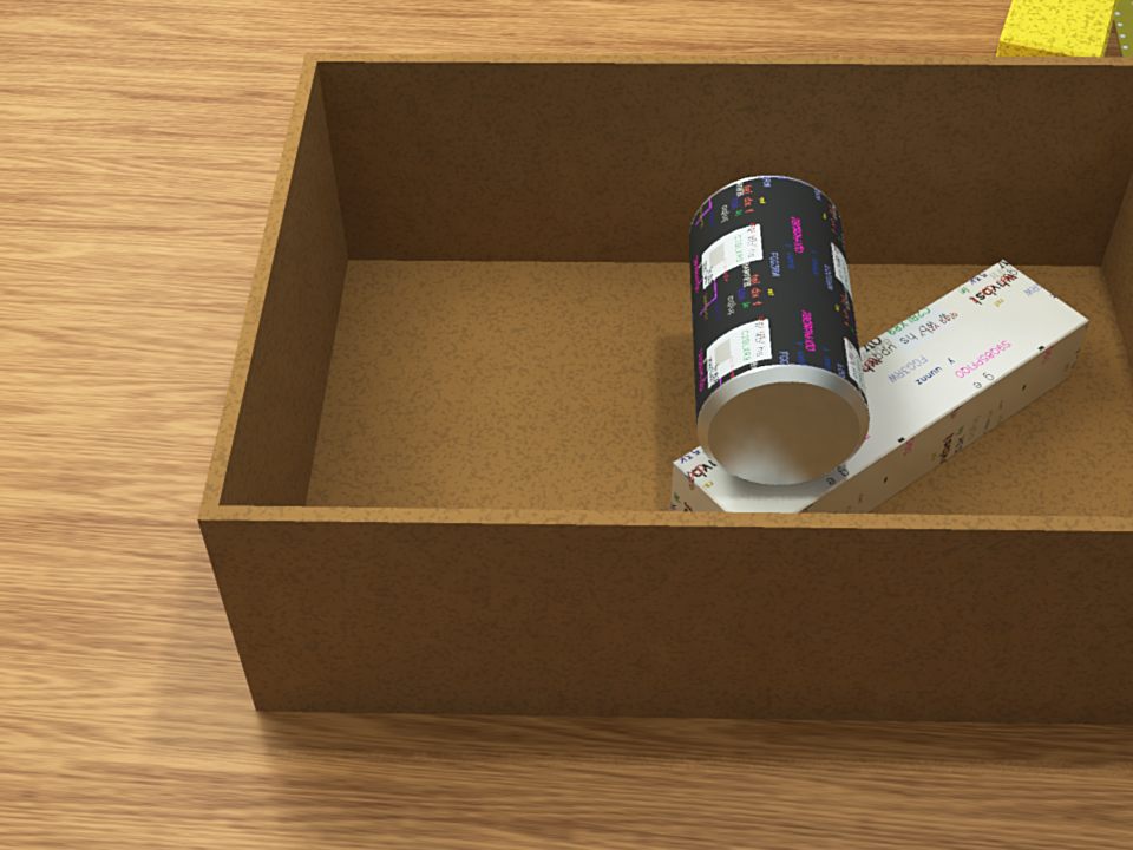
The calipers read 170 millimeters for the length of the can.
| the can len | 170 millimeters |
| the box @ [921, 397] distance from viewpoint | 844 millimeters |
